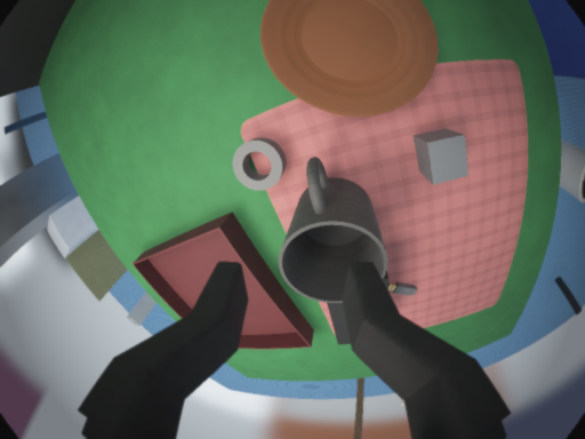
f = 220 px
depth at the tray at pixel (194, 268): 35.2 centimetres
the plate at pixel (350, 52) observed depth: 15.8 centimetres
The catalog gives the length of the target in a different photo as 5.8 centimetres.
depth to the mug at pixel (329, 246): 27 centimetres
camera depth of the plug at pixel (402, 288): 28.2 centimetres
